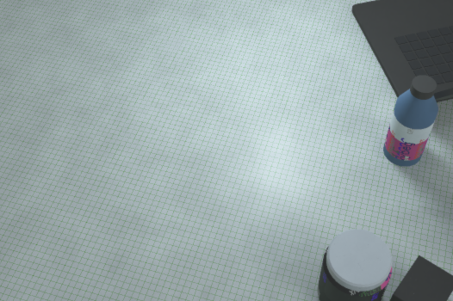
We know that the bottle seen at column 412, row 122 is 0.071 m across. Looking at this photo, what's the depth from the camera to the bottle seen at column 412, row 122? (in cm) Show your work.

Physical size ≈ 7.1 cm (from the question)
Edges: (393, 114), (432, 127)
Size in pixels = √((432 − 393)² + (127 − 114)²) = 41 px
Focal length ≈ 630 px
Distance = focal length × physical size / size in pixels = 630 × 7.1 / 41 = 109.1 cm
